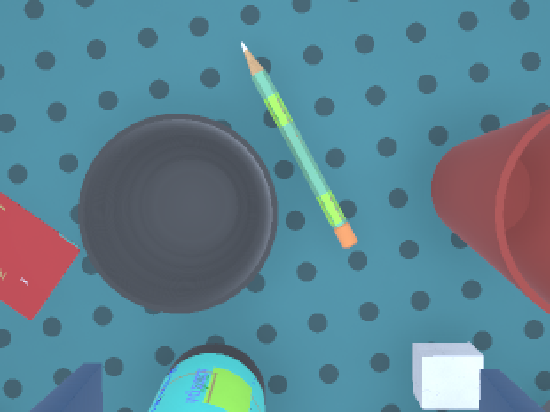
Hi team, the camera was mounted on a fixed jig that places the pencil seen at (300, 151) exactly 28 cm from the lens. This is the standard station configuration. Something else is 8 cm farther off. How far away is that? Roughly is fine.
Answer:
Going by the figure you gave, it's 36 cm.
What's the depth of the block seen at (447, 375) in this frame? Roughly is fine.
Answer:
The depth is 28 cm.
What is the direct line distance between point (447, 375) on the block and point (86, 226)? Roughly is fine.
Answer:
Straight line: 22 cm.
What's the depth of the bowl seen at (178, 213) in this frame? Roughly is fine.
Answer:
The camera is 29 cm from the bowl seen at (178, 213).
